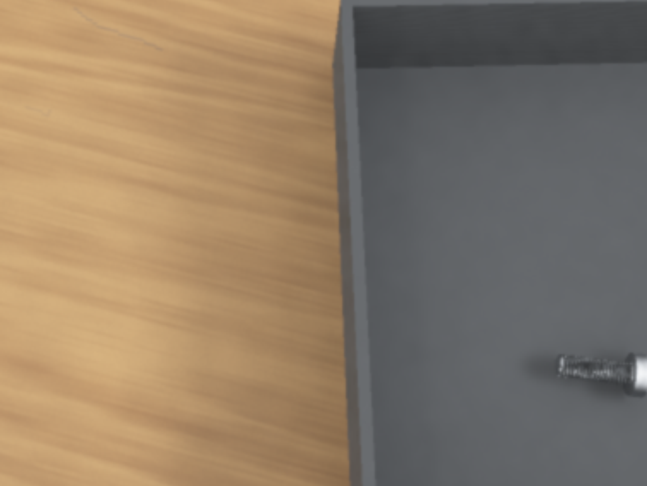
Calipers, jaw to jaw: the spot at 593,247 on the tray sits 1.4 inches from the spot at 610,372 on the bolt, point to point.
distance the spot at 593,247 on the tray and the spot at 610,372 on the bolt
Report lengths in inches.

1.4

